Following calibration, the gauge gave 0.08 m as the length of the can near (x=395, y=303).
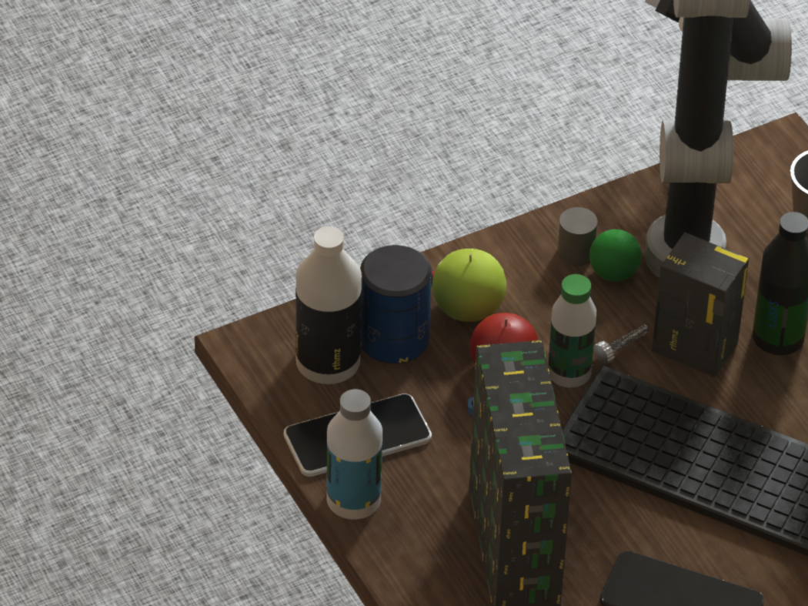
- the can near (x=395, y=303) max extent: 0.08 m
